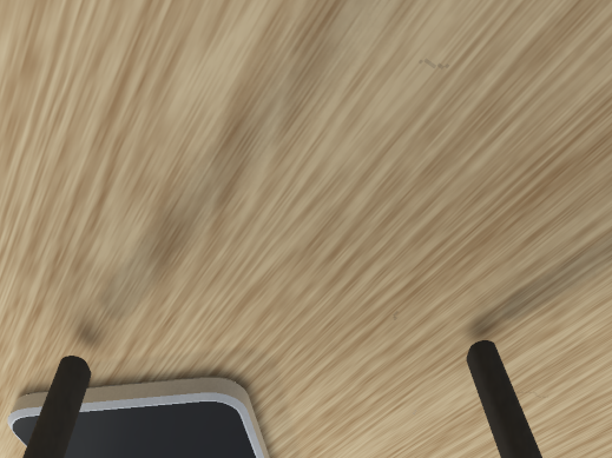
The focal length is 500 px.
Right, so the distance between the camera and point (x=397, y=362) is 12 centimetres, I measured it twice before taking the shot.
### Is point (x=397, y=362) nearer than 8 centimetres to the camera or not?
no

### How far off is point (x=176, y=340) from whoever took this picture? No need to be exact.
11 centimetres.

